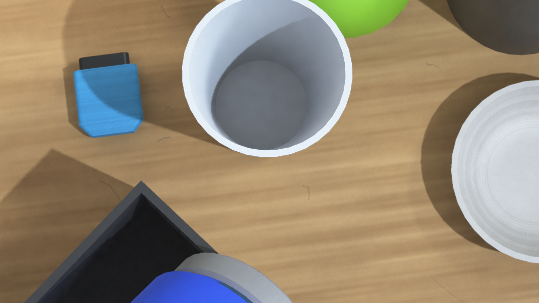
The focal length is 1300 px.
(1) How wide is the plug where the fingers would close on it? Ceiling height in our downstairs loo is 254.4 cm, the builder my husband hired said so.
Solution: 3.3 cm
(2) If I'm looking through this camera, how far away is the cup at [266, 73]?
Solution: The depth is 67.2 cm.
